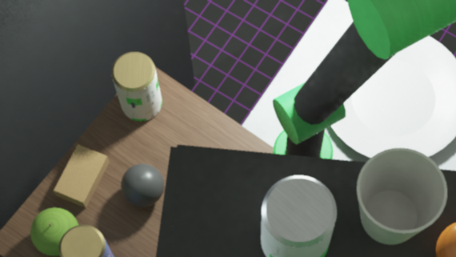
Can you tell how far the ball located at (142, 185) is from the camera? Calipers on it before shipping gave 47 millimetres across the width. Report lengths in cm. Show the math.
True size = 4.7 cm (given)
Edges: (123, 194), (162, 175)
Size in pixels = sqrt((162 - 123)^2 + (194 - 175)^2) = 43 px
Focal length ≈ 970 px
Distance = focal length * true size / size in pixels = 970 * 4.7 / 43 = 106.0 cm
